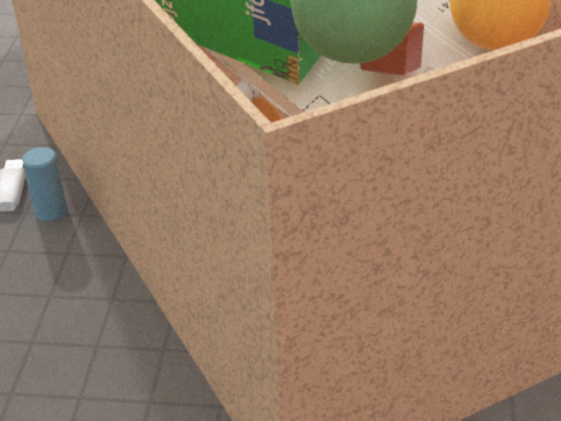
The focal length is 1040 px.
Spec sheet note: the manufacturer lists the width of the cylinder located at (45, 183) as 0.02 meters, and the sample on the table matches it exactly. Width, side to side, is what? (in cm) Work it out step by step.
True size ≈ 2.0 cm (given)
So the width is 2.0 cm.
